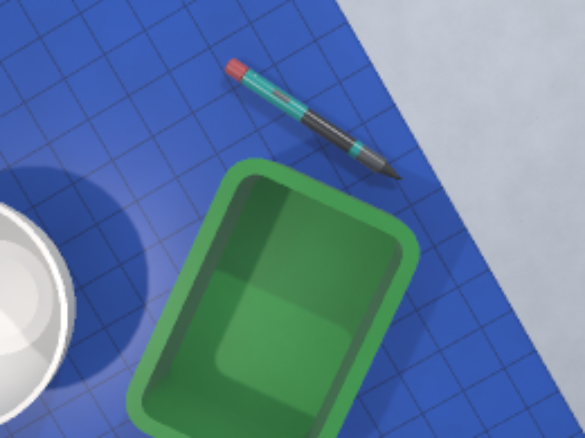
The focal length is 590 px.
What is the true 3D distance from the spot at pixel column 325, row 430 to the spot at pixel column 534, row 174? About 78 cm
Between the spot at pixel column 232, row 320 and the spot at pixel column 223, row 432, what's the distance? About 6 cm
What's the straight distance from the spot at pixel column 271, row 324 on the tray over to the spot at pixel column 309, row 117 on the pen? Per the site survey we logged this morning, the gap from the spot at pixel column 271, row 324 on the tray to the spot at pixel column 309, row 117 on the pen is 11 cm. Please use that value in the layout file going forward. 11 cm
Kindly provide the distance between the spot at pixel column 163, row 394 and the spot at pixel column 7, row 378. About 8 cm
